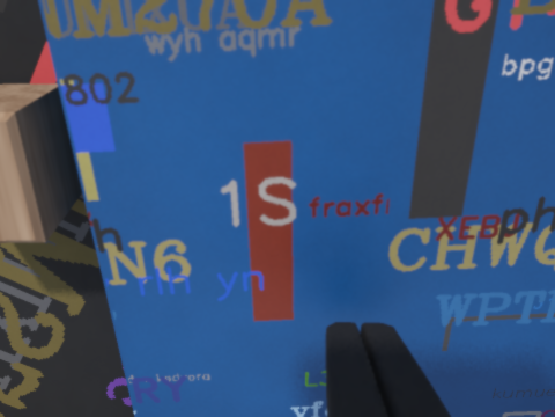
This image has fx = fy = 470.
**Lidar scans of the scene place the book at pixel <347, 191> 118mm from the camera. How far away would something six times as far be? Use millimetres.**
708mm

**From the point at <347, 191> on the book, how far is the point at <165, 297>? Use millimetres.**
58mm

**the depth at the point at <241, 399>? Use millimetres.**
149mm

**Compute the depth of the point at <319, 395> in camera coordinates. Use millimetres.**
150mm

